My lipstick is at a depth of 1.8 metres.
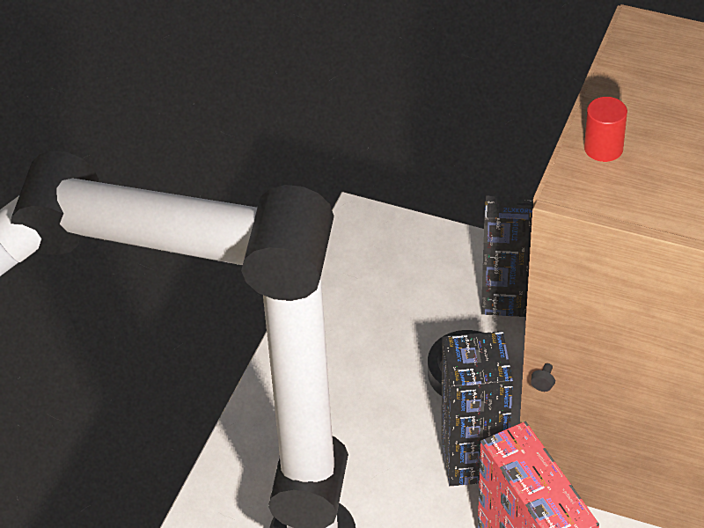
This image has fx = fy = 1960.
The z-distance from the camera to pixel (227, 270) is 3.63 metres.
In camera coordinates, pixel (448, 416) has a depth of 2.31 metres.
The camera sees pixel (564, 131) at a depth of 2.09 metres.
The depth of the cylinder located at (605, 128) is 2.02 metres.
